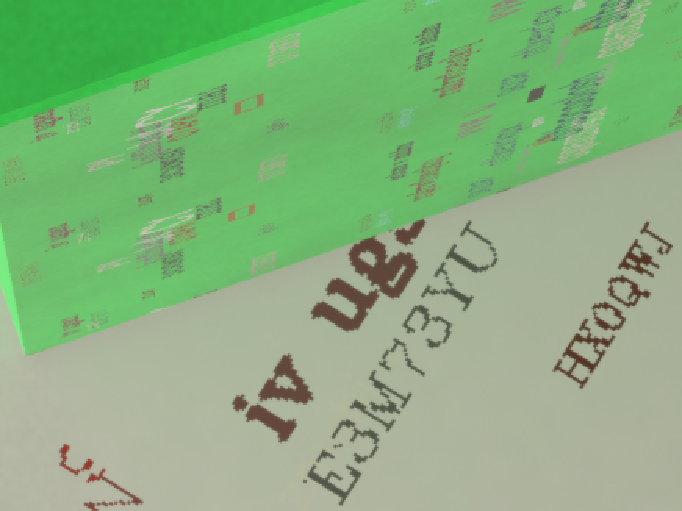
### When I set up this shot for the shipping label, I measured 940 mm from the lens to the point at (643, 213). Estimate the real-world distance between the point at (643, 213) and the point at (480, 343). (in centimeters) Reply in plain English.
3 centimetres

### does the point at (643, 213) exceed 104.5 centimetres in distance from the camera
No

